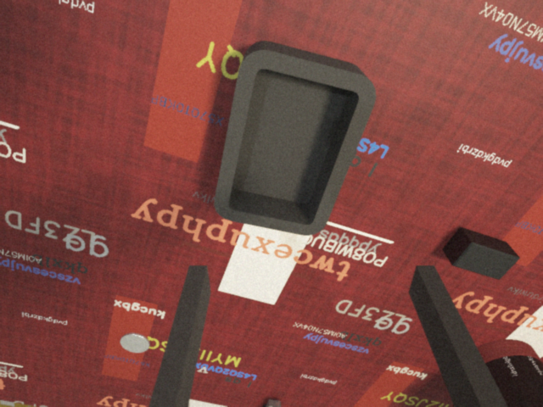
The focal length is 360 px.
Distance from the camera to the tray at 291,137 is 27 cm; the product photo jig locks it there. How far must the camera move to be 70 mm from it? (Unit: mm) 200 mm.
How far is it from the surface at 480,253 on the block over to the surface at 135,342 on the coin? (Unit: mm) Approximately 359 mm.
